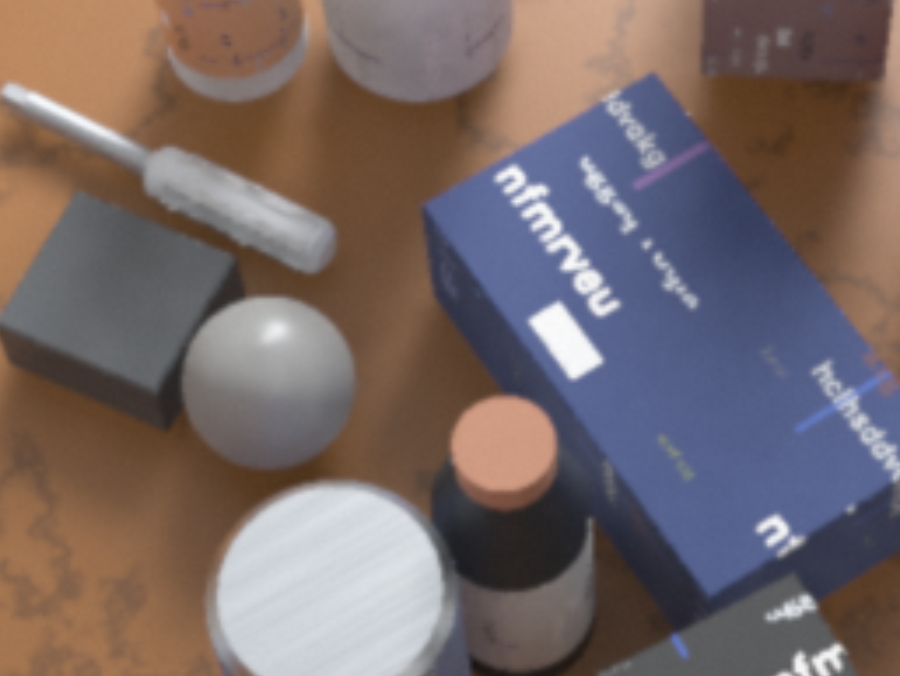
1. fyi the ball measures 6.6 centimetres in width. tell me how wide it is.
6.6 centimetres
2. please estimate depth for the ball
126.9 centimetres
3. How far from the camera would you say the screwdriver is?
135.7 centimetres
